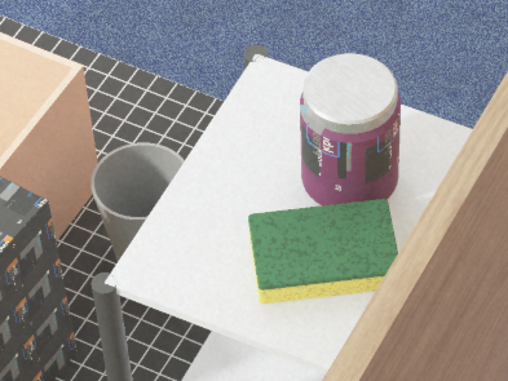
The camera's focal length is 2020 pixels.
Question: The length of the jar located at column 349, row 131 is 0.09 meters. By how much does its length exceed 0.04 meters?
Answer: 0.05 meters

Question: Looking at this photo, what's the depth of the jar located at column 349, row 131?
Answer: 1.18 meters

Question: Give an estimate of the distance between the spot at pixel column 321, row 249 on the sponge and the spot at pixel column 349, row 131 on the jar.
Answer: 0.08 meters

